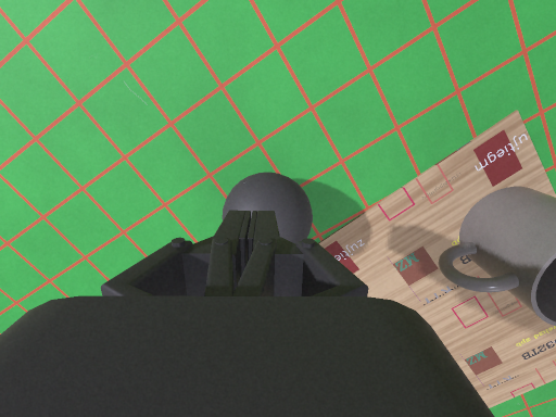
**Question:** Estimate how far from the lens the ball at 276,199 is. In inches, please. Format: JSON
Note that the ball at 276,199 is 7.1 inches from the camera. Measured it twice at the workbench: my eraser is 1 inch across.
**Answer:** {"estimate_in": 7.1}

